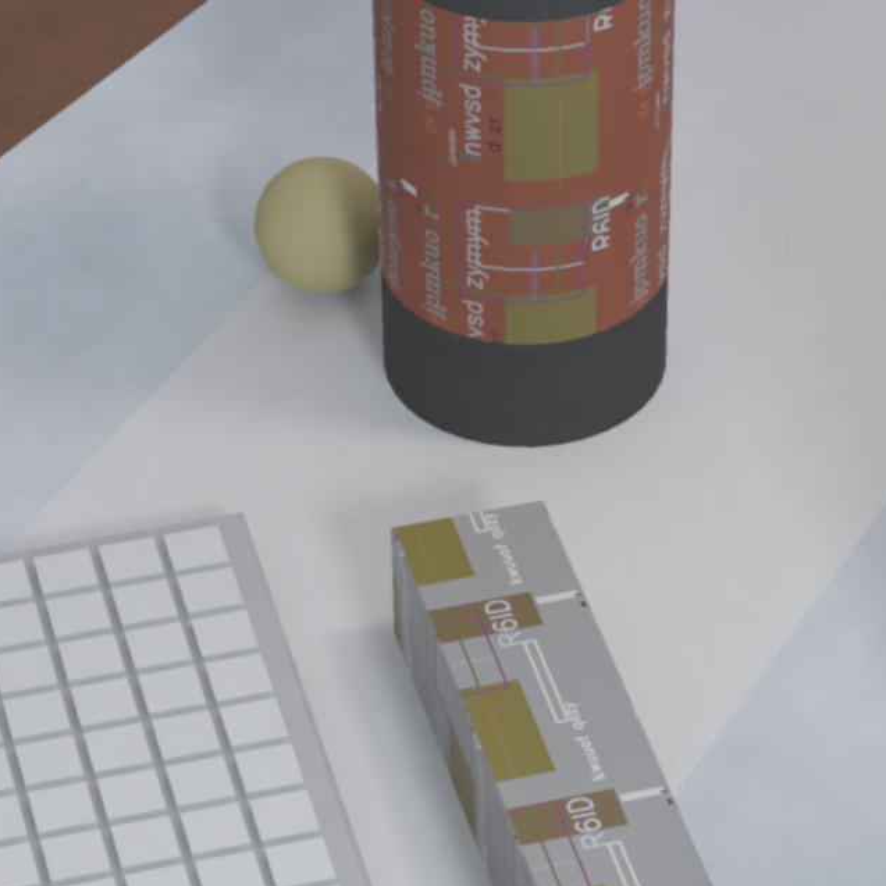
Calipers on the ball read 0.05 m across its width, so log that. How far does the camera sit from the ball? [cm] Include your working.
Physical size ≈ 5.0 cm (as stated)
Edges: (255, 224), (377, 224)
Size in pixels = 377 - 255 = 122 px
Focal length ≈ 4450 px
Depth = focal length · physical size / size in pixels = 4450 · 5.0 / 122 = 182.4 cm
